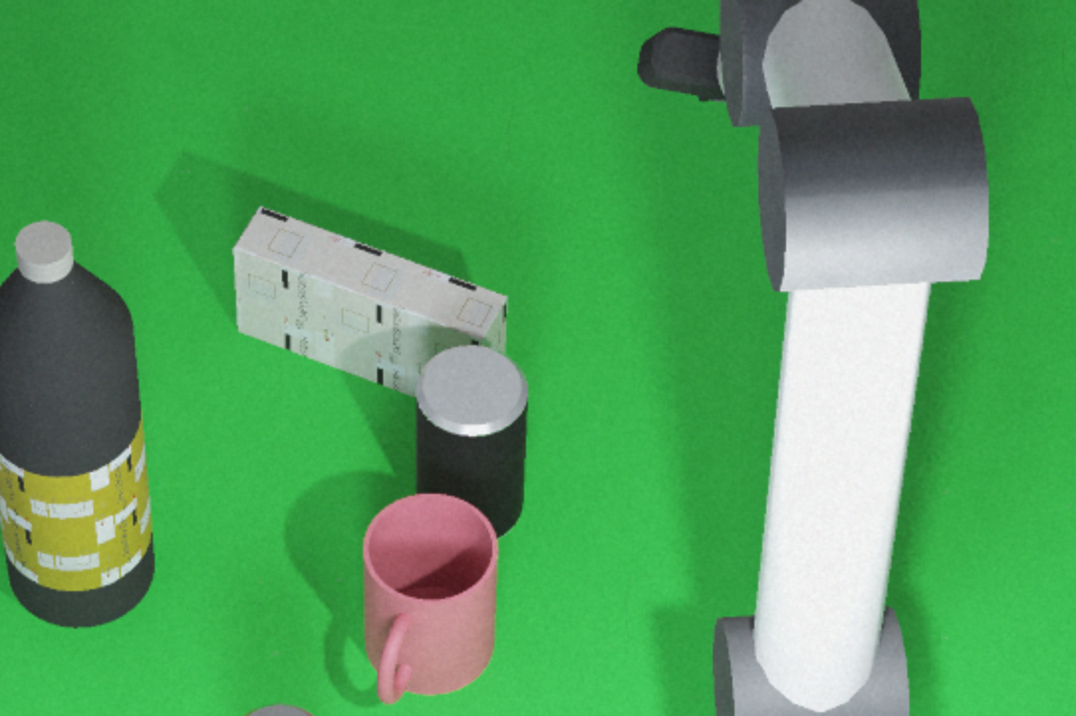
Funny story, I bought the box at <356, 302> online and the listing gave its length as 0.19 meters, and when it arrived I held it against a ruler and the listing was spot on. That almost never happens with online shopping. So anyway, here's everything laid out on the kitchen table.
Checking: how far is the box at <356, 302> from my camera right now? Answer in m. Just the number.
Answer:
3.04
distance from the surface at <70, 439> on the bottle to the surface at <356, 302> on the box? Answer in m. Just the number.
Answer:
0.34
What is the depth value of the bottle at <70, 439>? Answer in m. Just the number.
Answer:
2.77
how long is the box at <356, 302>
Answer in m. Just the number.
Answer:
0.19
